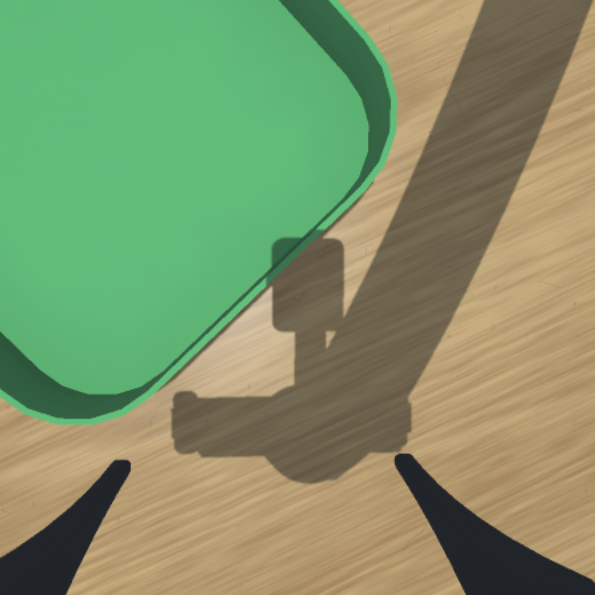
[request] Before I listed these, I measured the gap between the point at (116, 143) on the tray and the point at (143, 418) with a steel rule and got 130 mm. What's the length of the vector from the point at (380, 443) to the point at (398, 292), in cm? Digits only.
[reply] 7.5
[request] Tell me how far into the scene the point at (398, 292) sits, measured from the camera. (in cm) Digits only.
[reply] 24.3
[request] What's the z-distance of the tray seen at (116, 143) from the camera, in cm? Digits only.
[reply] 22.2
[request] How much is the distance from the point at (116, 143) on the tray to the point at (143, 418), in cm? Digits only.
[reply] 13
